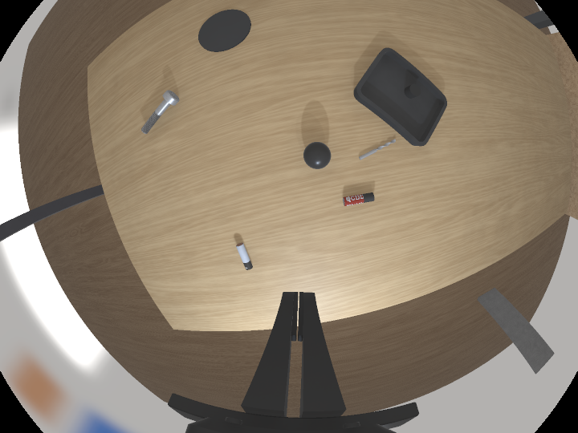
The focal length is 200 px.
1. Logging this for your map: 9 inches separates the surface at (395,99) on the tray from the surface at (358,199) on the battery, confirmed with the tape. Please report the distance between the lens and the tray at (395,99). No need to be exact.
13 inches from the camera.
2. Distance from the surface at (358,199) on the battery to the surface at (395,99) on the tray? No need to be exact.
It comes to 9 inches.
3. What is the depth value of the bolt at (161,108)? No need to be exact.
13 inches from the camera.
